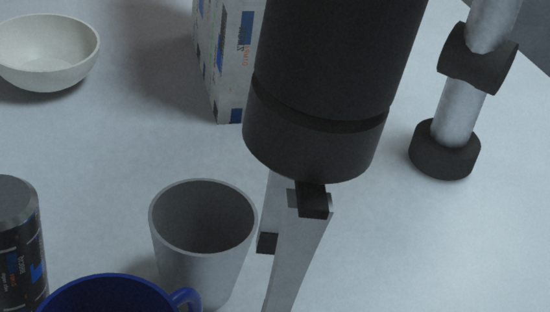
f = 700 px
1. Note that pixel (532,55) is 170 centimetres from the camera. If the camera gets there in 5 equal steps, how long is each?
34 centimetres
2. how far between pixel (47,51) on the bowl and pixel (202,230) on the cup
~32.9 centimetres
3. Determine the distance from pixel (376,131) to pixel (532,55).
~153.3 centimetres
